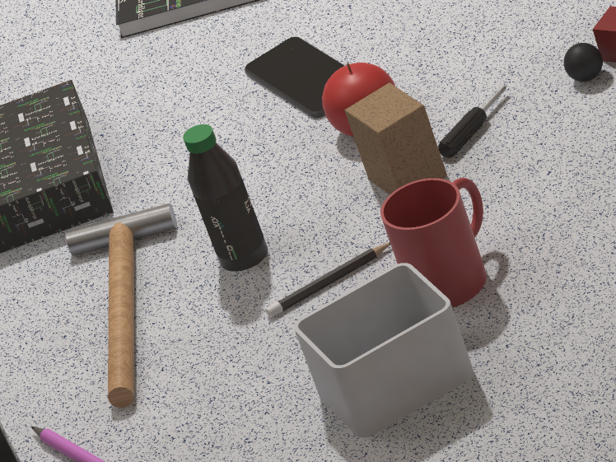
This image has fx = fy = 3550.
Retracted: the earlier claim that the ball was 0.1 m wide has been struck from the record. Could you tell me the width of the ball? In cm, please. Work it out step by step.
Distance ≈ 360.3 cm
Edge pixels: (564, 62), (602, 62)
Size in the image = 602 − 564 = 38 px
Actual size = distance × size in the image / focal length = 360.3 × 38 / 3550 = 3.9 cm
